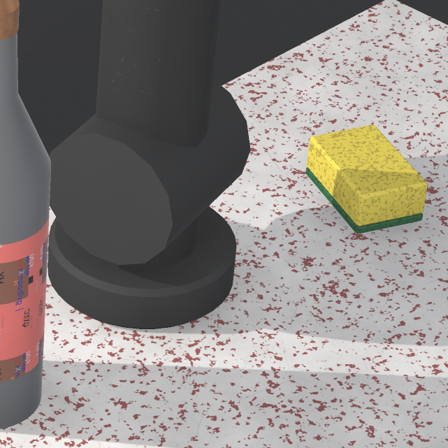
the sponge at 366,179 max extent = 0.09 m.
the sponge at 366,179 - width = 0.06 m.
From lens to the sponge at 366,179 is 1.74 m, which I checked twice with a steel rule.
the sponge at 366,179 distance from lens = 1.74 m.
